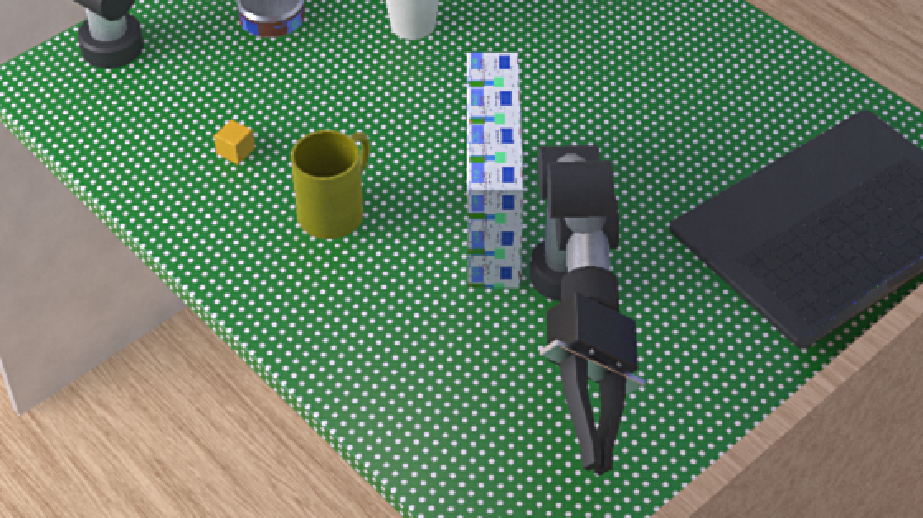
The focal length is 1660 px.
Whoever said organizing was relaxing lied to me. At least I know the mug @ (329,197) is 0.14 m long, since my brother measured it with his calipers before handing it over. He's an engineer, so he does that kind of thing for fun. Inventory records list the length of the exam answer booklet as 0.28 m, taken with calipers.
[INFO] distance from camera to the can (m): 2.45
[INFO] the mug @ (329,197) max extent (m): 0.14
